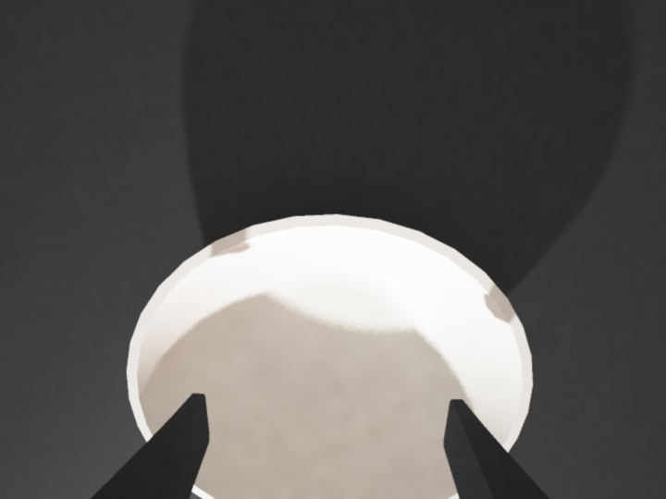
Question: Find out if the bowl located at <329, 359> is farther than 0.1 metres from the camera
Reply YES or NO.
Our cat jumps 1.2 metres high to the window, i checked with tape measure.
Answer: YES.

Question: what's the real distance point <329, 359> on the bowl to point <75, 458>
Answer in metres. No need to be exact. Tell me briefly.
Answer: Around 0.13 metres.

